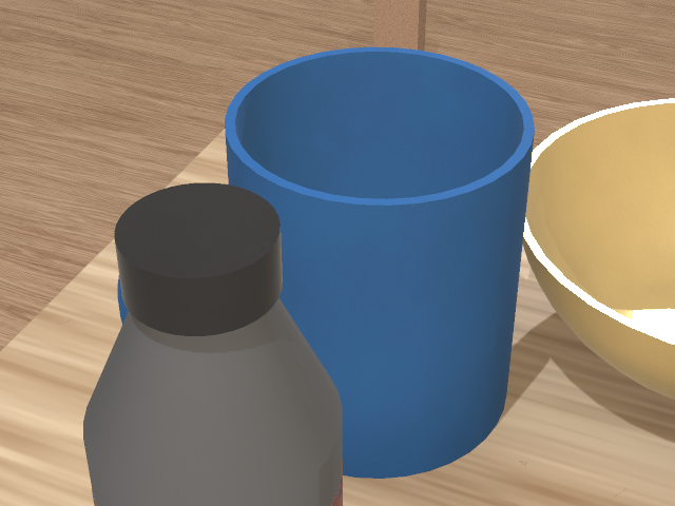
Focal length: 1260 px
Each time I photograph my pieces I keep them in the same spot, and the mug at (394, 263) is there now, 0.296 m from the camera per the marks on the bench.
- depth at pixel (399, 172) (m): 0.369
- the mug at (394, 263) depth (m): 0.296
